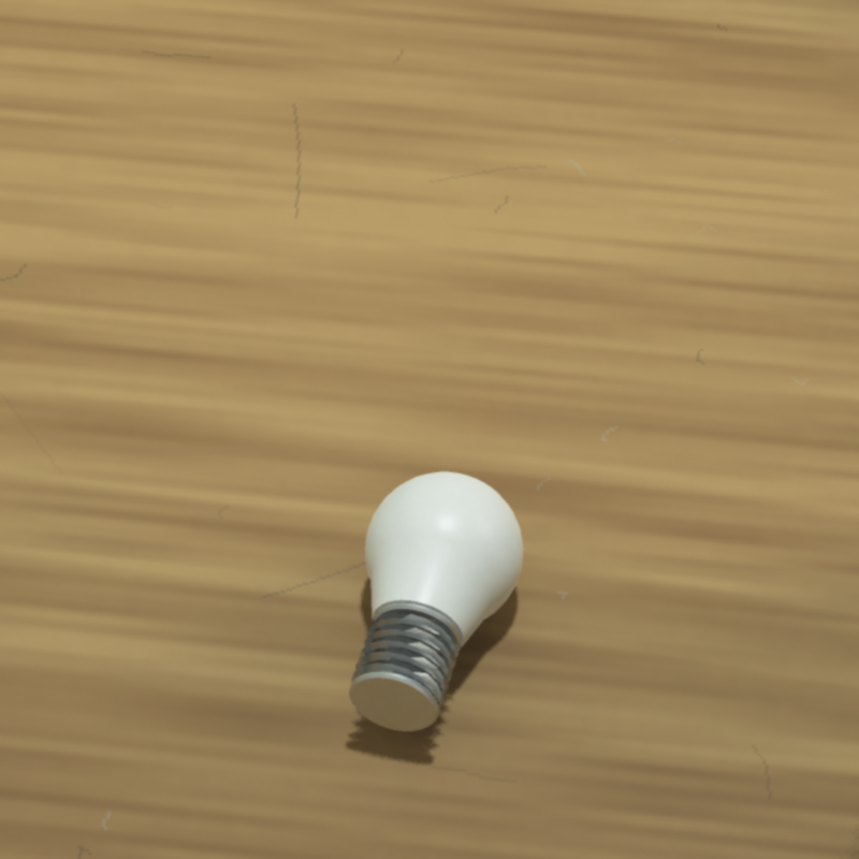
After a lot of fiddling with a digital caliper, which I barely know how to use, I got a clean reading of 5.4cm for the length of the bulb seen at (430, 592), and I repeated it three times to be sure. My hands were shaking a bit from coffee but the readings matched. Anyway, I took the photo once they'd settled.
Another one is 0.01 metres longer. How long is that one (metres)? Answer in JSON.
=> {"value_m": 0.064}
